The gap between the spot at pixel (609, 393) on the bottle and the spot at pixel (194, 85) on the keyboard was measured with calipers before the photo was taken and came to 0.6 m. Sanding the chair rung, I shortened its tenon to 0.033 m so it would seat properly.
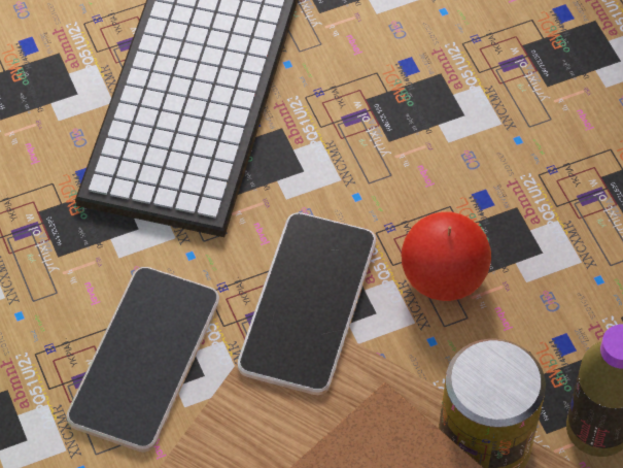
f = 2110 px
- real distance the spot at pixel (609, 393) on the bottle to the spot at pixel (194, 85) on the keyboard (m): 0.6
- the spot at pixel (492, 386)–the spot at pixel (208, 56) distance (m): 0.6
